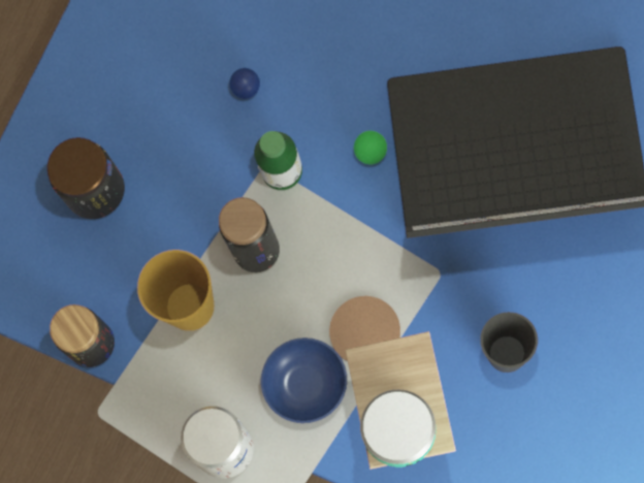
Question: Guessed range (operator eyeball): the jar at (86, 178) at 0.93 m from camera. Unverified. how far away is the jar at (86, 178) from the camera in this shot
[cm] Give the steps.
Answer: Real size: about 7.8 cm
Endpoints: (59, 196), (111, 160)
Size in the image = sqrt((111 - 59)^2 + (196 - 160)^2) = 63 px
Focal length: about 1580 px
Distance = focal length * real size / size in the image = 1580 * 7.8 / 63 = 195.6 cm
